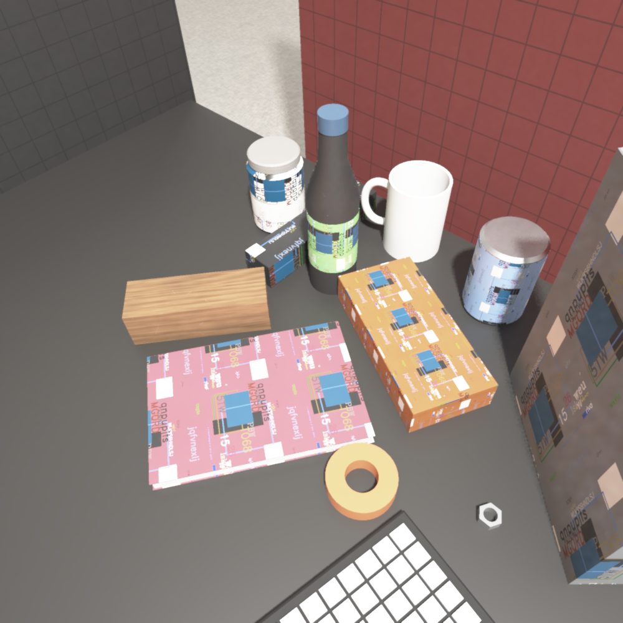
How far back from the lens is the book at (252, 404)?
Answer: 21.5 in
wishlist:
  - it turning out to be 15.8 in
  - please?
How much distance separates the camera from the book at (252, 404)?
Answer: 21.5 in
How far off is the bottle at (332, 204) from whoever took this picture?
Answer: 21.8 in
